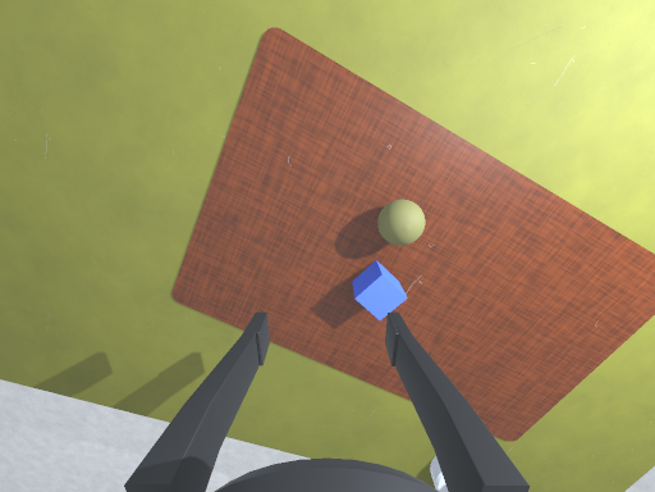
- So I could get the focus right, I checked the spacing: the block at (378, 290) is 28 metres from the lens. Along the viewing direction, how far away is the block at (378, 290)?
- About 0.235 metres, going by the photo. Is 28 metres a typo?
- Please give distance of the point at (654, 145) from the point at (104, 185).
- approx. 0.49 metres
